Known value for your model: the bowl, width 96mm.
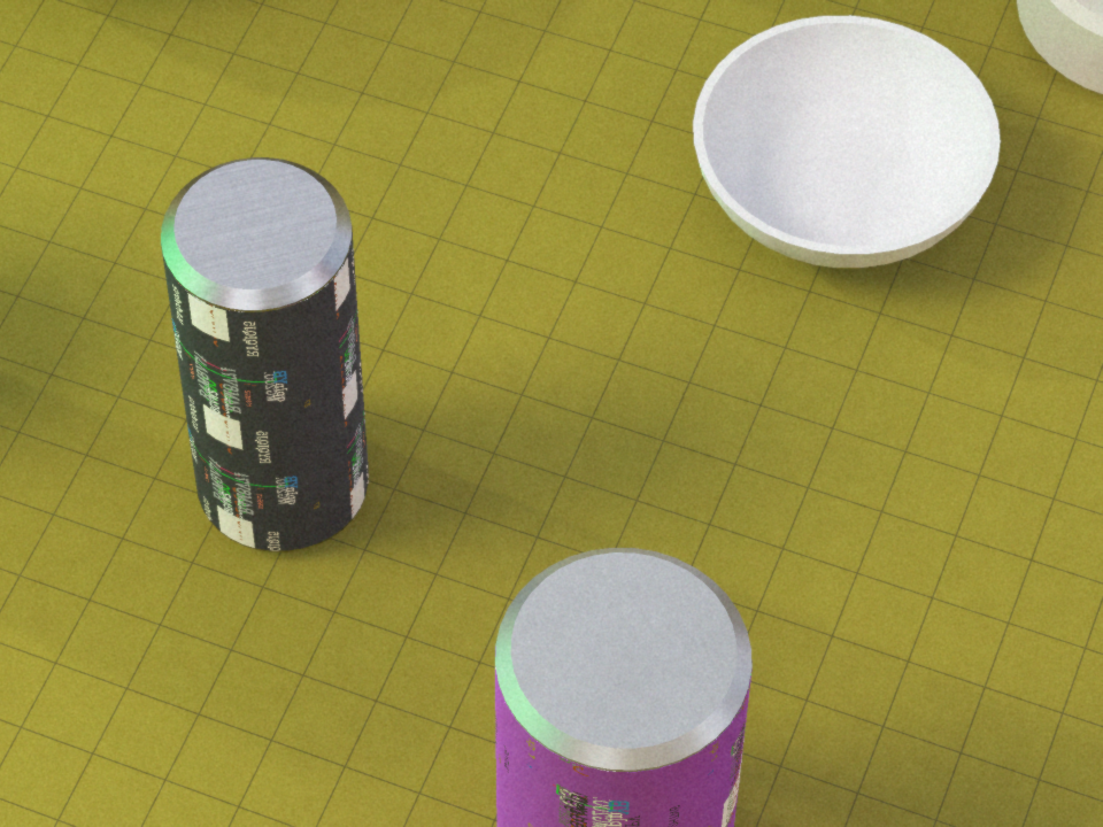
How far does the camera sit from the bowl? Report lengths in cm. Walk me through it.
Real size = 9.6 cm (from the question)
Endpoints: (694, 141), (999, 141)
Size in pixels = 999 - 694 = 305 px
Focal length ≈ 3390 px
Depth = focal length · real size / size in pixels = 3390 · 9.6 / 305 = 106.7 cm
